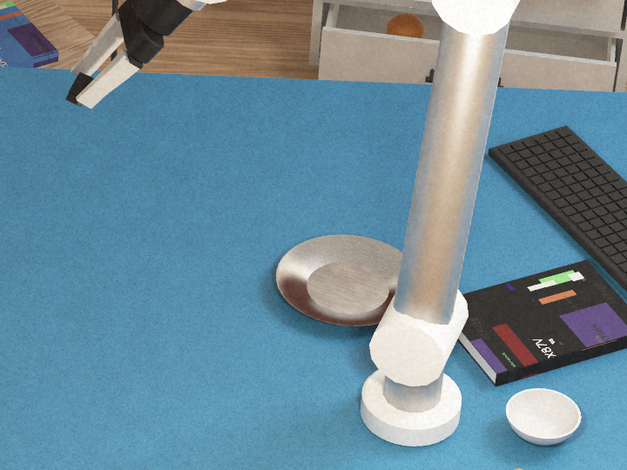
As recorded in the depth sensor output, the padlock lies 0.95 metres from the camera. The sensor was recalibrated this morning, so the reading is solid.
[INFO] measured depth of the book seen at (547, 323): 3.5 metres
